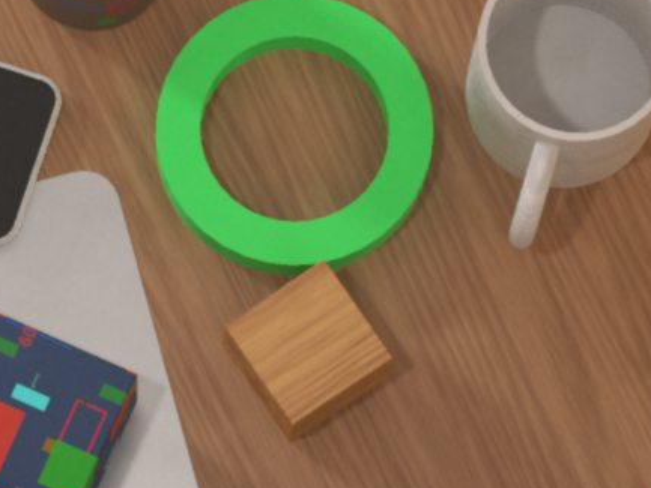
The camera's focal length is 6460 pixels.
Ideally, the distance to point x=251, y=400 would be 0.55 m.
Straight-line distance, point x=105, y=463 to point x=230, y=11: 0.19 m.
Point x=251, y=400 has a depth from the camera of 2.59 m.
